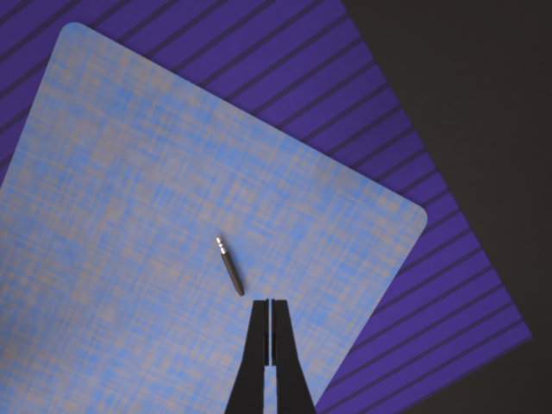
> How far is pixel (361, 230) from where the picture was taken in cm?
24
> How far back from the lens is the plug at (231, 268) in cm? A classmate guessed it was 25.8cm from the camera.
23.7
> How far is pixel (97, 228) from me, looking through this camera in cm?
23.8
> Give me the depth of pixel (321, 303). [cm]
24.9
